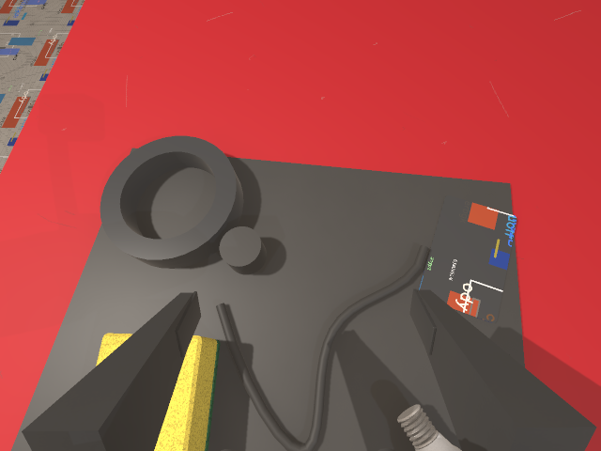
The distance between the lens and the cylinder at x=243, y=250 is 23.9 centimeters.
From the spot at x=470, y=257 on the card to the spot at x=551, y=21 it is 27.1 centimeters.
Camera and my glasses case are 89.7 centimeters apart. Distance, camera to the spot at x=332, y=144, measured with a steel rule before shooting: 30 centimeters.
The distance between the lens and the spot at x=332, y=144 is 30 centimeters.
